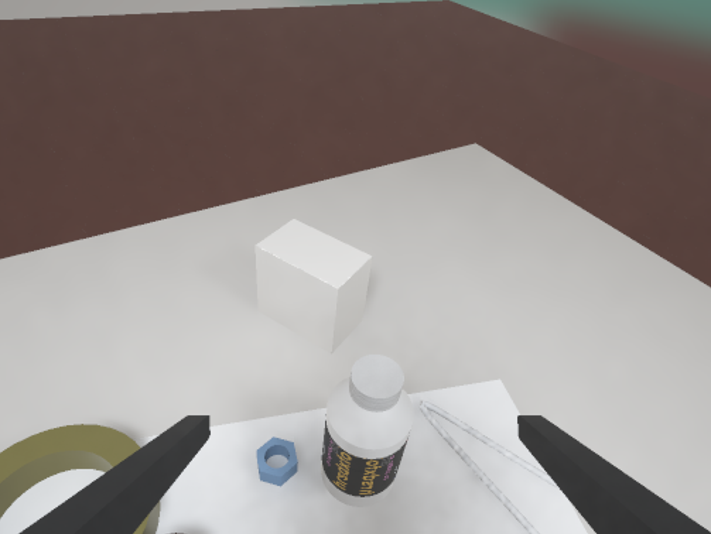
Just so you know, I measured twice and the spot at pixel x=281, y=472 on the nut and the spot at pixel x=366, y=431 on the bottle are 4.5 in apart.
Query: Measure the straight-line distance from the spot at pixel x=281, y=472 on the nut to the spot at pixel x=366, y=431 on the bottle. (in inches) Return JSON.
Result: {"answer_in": 4.5}
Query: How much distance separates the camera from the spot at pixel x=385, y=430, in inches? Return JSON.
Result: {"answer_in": 14.3}
